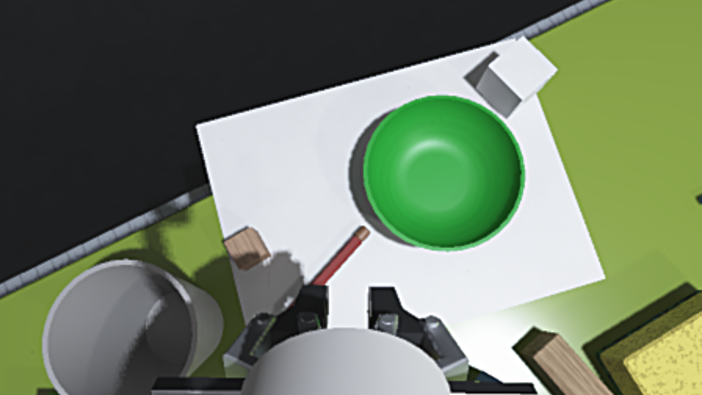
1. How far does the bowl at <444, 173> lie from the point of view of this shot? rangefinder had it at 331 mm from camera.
331 mm
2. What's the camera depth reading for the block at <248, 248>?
303 mm
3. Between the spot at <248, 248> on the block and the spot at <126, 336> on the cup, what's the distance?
96 mm
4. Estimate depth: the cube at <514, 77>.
314 mm
